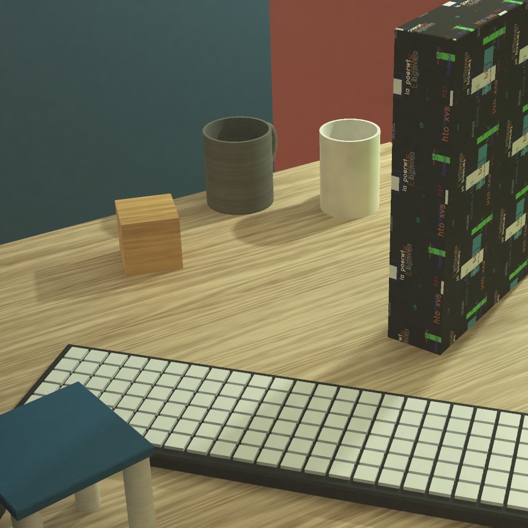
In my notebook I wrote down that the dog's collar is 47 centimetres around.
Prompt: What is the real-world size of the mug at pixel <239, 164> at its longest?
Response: About 11.5 centimetres.

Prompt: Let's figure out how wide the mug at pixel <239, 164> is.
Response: About 7.6 centimetres.

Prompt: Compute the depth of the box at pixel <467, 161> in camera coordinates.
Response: About 97.2 centimetres.

